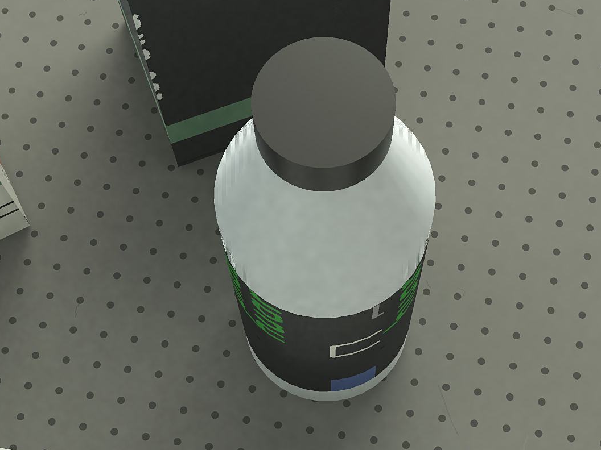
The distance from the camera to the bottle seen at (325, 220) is 27.3cm.
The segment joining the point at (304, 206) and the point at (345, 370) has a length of 10.6cm.
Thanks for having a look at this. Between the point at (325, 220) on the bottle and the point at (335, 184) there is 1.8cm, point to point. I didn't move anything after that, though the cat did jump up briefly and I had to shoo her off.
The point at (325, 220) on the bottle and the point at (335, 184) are 1.8cm apart.
